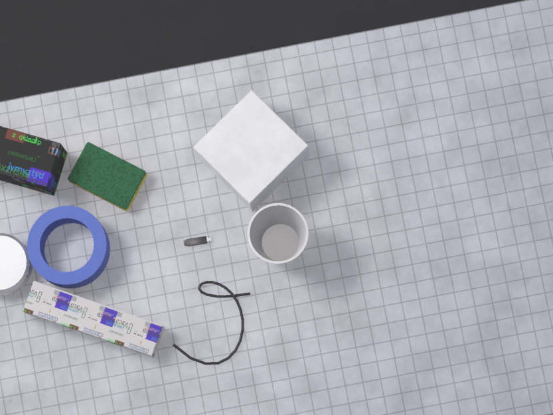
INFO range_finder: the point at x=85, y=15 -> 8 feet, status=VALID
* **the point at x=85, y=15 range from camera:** 8 feet
